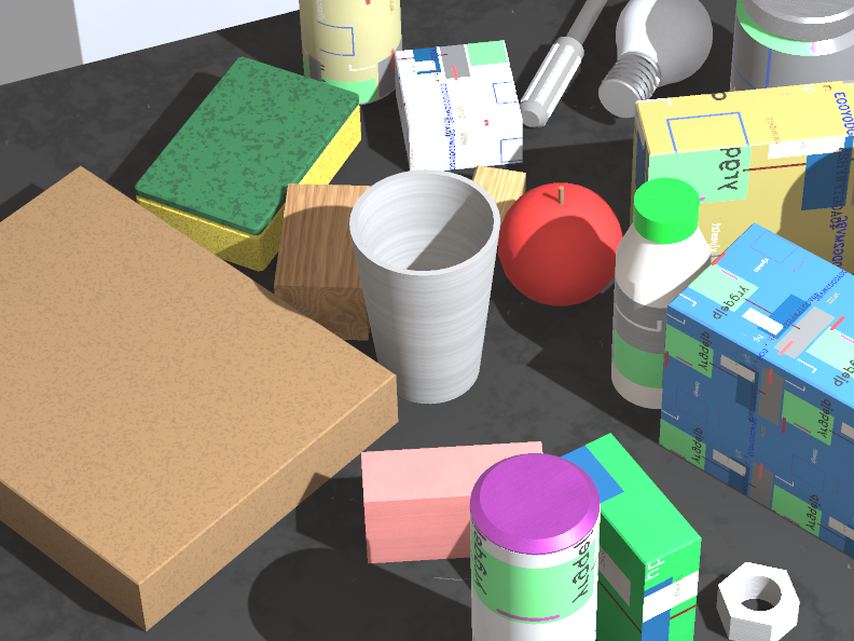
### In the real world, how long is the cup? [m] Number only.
0.11

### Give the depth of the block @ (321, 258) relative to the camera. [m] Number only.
1.34

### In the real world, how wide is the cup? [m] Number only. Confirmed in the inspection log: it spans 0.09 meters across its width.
0.09

